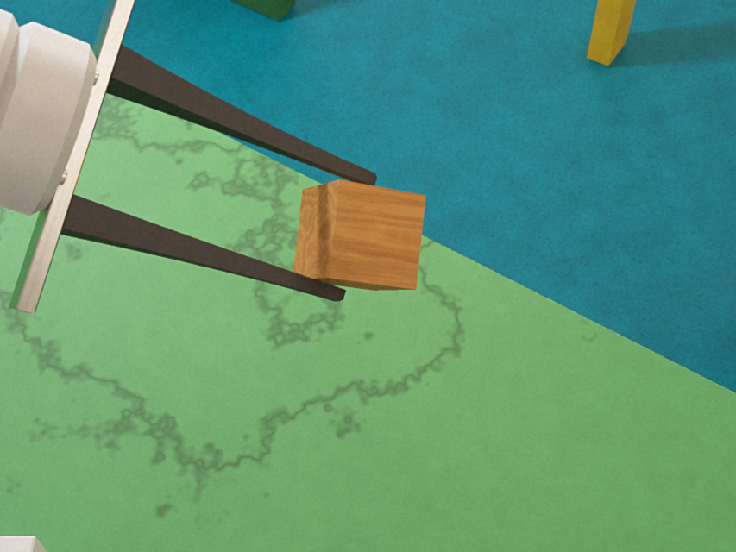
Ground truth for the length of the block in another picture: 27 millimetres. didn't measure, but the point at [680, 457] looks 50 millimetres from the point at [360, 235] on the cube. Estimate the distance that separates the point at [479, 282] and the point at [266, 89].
1215 millimetres
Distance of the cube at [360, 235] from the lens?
366 millimetres
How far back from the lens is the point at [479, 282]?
578 millimetres
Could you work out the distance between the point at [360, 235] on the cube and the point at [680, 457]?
241 millimetres
